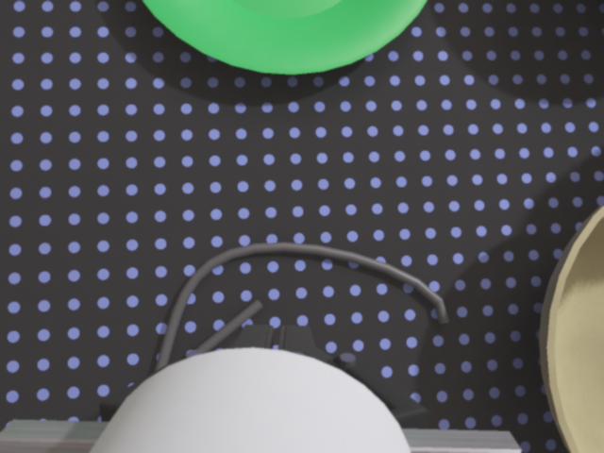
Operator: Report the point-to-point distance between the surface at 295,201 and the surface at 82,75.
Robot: 0.121 m
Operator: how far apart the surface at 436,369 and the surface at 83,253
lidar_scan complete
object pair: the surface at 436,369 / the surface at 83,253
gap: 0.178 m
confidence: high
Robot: 0.178 m
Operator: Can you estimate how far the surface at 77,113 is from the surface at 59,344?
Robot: 0.109 m
